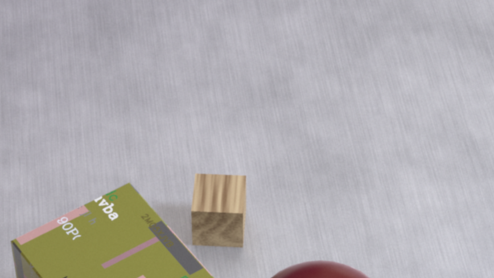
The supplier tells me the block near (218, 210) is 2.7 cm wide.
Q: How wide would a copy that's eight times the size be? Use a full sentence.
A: It works out to 21.6 cm.
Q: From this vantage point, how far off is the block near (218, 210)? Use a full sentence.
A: Seen from the camera, the block near (218, 210) lies at a depth of 80.7 cm.
